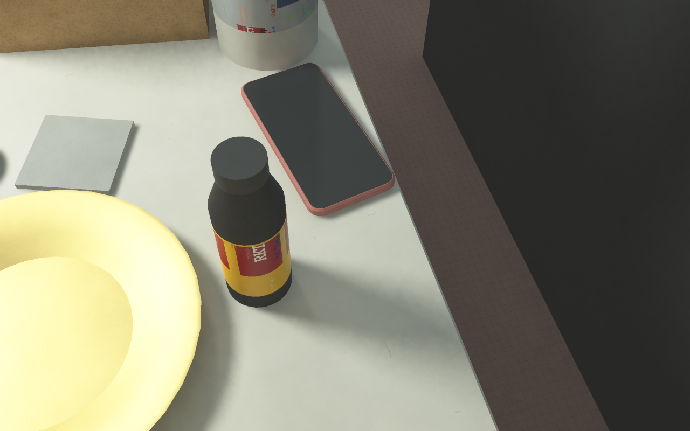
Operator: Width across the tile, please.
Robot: 2.8 inches.
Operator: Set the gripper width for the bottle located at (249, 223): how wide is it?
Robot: 1.7 inches.
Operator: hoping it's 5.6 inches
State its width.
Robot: 1.7 inches.
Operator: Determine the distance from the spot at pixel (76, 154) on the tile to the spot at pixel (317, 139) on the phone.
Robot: 7.2 inches.
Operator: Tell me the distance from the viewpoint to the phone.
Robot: 20.8 inches.
